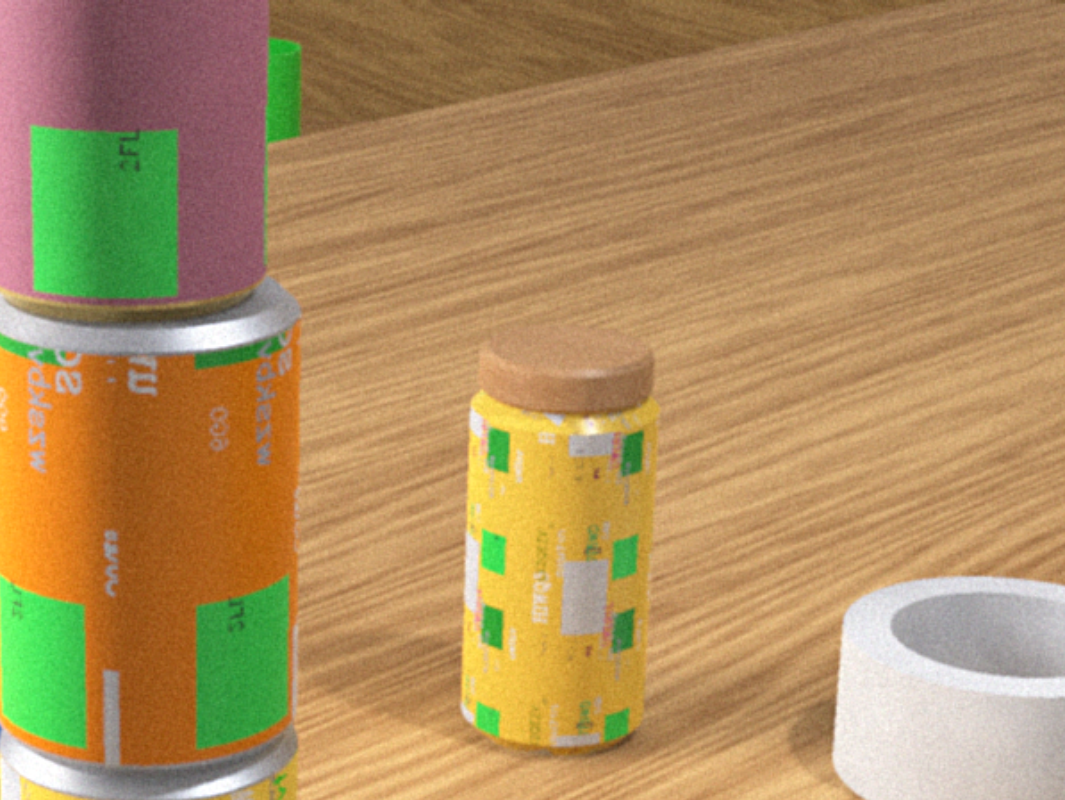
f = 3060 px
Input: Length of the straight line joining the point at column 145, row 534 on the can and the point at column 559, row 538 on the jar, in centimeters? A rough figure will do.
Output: 30
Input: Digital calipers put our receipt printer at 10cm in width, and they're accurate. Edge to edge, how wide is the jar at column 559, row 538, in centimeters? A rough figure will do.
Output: 6
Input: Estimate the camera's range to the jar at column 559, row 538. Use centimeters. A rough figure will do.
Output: 98
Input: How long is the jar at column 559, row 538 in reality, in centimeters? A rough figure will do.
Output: 14
